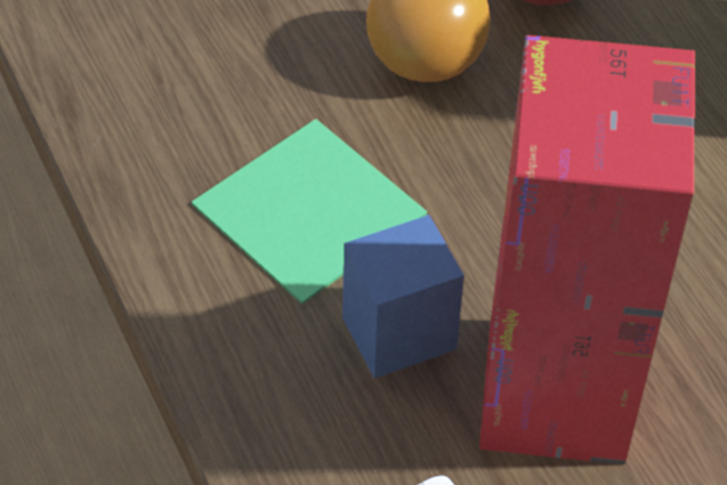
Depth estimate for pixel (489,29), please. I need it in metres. about 0.991 m
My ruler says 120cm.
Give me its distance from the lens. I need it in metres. 1.2 m
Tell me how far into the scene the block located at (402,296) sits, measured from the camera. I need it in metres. about 1.017 m
